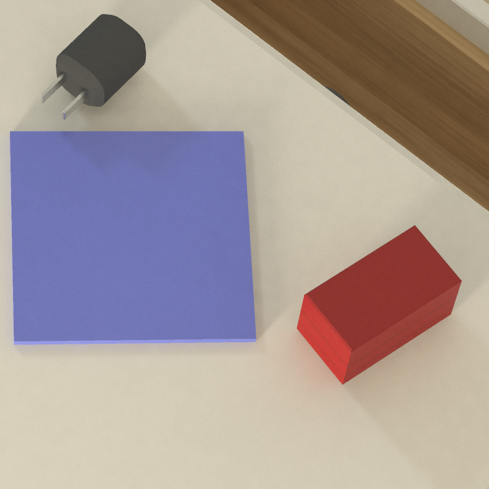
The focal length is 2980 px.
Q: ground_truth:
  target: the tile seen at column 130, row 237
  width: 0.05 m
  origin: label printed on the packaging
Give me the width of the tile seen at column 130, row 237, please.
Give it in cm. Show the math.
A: Actual size ≈ 5.0 cm (given)
So the width is 5.0 cm.
